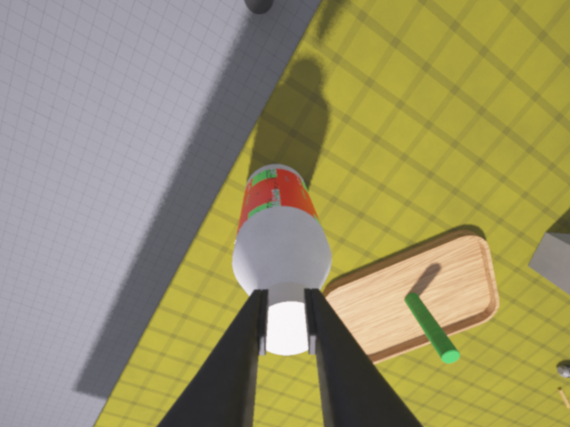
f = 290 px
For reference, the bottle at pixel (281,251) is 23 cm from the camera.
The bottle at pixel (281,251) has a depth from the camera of 23 cm.
